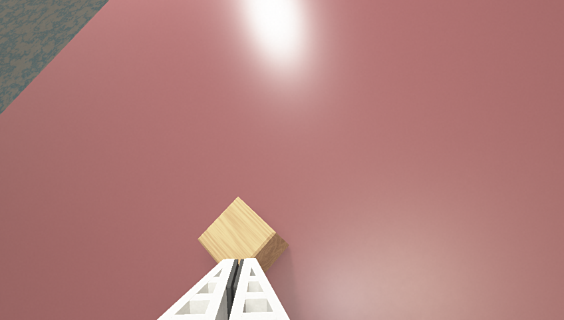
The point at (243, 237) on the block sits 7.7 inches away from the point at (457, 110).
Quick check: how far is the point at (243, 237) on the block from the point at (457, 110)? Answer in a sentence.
The distance from the point at (243, 237) on the block to the point at (457, 110) is 7.7 inches.
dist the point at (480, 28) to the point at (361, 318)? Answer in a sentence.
A string stretched from the point at (480, 28) to the point at (361, 318) would measure 10.7 inches.
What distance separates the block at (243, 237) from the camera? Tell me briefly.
The block at (243, 237) sits 7.4 inches from the camera.
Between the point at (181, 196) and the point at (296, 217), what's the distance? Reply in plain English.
Straight-line distance, the point at (181, 196) to the point at (296, 217): 4.3 inches.
